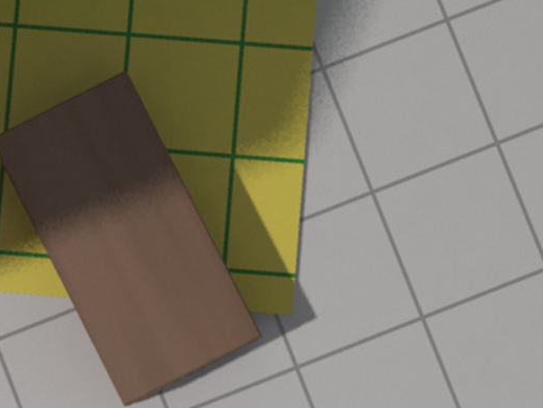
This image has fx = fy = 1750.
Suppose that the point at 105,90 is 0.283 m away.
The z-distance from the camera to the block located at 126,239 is 0.281 m.
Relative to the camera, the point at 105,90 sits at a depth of 0.283 m.
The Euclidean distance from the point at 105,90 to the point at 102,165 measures 0.012 m.
